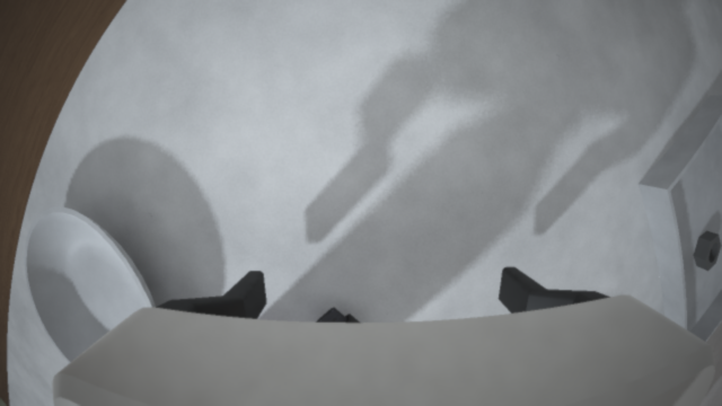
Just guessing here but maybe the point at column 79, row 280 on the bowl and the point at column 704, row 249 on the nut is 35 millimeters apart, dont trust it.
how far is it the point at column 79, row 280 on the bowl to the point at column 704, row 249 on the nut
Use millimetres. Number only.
441

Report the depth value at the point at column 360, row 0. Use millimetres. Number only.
129

